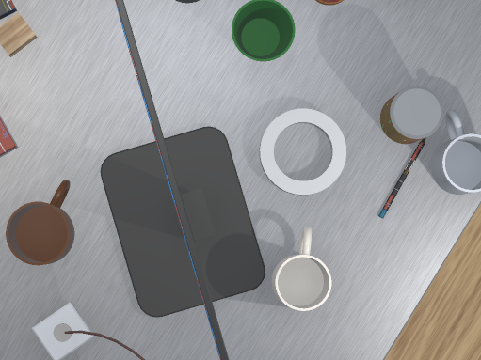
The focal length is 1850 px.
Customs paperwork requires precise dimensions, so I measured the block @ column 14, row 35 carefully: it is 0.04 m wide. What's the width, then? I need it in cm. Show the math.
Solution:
True span = 4.0 cm, as given
So the width is 4.0 cm.
